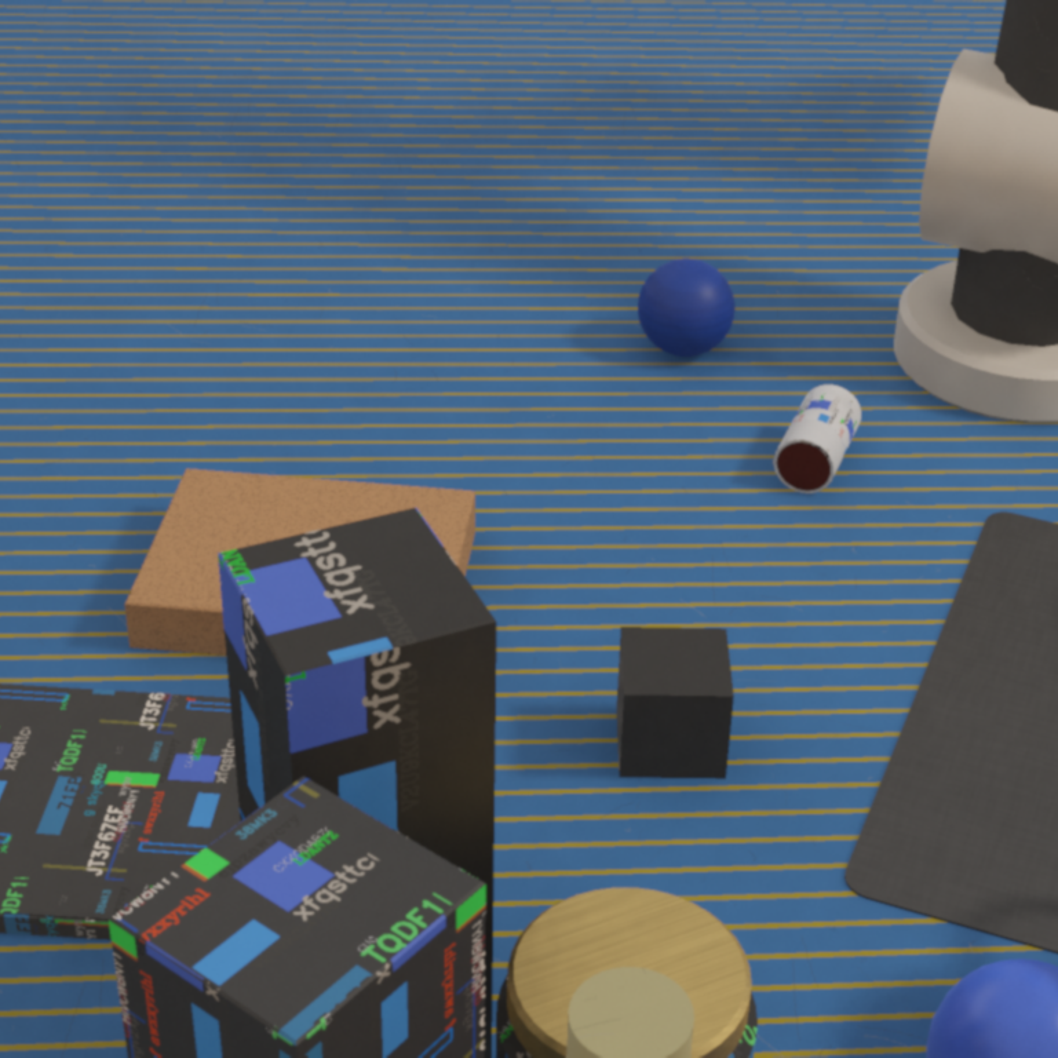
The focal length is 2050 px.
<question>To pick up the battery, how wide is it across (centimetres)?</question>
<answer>Around 3.2 cm across.</answer>
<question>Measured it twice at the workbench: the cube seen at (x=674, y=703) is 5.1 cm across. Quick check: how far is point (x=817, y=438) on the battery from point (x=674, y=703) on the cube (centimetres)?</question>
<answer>Straight line: 25.7 cm.</answer>
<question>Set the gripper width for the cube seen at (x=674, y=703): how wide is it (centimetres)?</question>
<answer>That's given as 5.1 cm.</answer>
